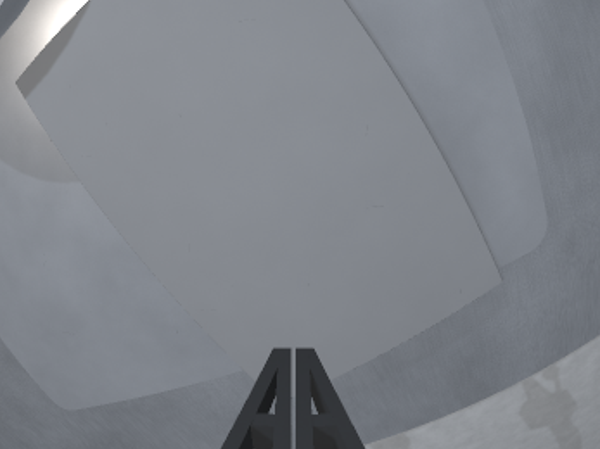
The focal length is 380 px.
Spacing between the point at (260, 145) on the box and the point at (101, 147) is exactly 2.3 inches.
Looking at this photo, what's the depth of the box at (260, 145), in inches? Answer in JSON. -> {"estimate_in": 4.8}
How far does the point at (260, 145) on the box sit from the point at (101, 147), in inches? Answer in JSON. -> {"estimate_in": 2.3}
